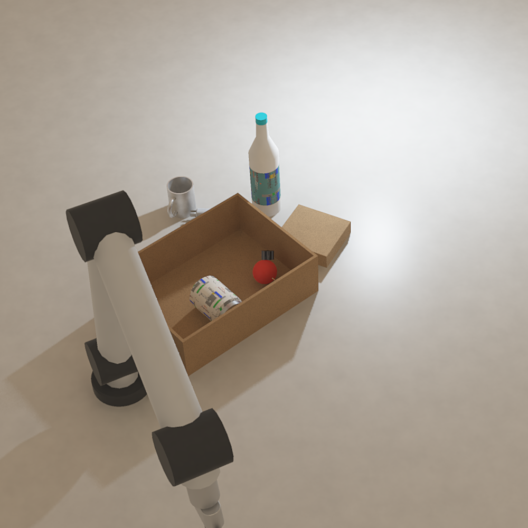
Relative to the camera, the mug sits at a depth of 3.12 metres.
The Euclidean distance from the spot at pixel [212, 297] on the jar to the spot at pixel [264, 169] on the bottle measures 0.38 metres.
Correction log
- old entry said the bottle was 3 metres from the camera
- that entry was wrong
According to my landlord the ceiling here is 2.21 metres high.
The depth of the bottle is 3.04 metres.
